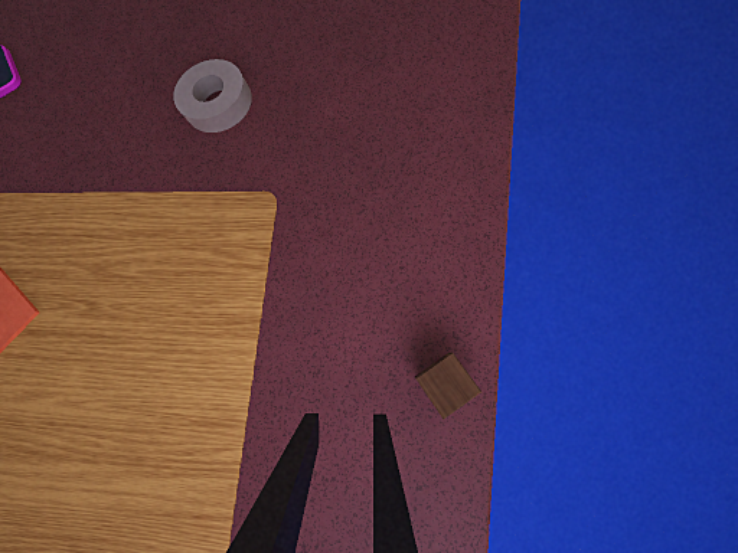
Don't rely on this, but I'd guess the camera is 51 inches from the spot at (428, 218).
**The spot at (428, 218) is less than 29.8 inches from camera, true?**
yes

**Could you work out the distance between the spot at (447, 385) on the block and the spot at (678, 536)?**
45 inches

